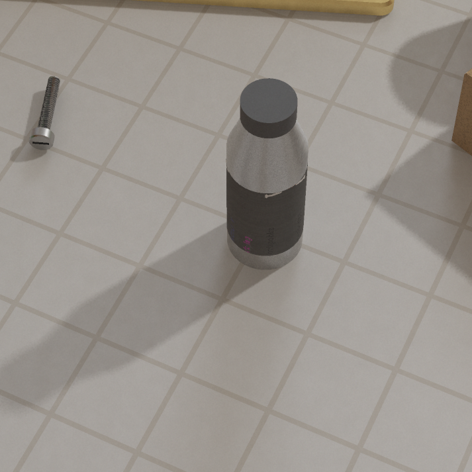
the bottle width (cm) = 4.3
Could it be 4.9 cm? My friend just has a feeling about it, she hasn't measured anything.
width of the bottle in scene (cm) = 4.3
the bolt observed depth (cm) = 91.5
